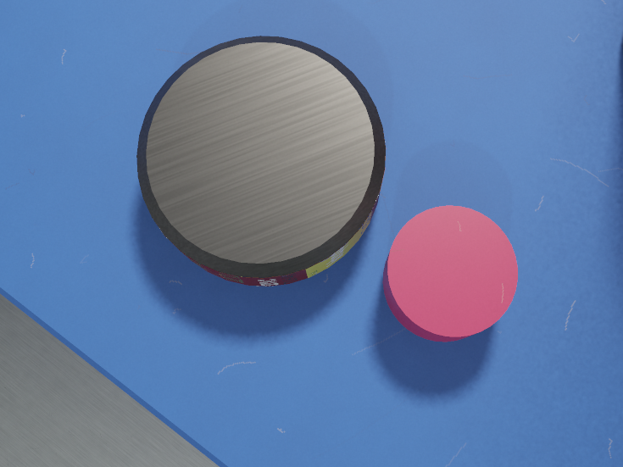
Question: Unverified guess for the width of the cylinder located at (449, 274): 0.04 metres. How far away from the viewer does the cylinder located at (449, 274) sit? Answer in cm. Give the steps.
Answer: Real span ~ 4.2 cm
Edges: (390, 250), (512, 299)
Span in the image = sqrt((512 - 390)**2 + (299 - 250)**2) = 131 px
Focal length ~ 910 px
Distance = focal length * real span / span in the image = 910 * 4.2 / 131 = 29.2 cm
